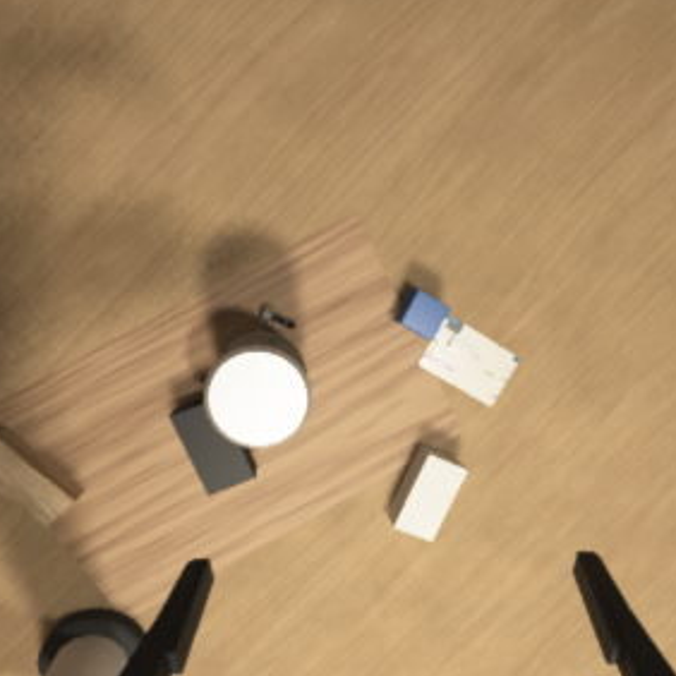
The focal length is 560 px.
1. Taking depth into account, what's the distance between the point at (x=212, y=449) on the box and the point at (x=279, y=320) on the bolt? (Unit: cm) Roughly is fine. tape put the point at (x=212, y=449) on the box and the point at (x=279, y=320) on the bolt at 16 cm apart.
I get 16 cm.
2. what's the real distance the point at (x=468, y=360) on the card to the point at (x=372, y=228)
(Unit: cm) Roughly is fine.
I get 19 cm.
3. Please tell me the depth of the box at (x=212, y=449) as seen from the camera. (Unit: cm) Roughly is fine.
62 cm from the camera.
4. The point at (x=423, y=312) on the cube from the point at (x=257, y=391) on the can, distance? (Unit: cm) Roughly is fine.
I get 21 cm.
